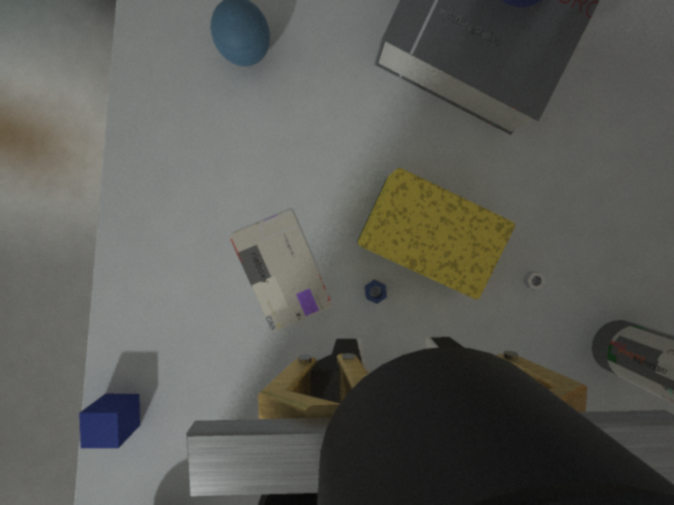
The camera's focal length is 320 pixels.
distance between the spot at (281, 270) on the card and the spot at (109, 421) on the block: 6.5 inches
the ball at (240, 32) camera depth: 8.1 inches
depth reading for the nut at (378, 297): 9.9 inches
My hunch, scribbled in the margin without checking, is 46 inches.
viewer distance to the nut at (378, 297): 9.9 inches
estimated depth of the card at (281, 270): 10 inches
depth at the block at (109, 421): 9.2 inches
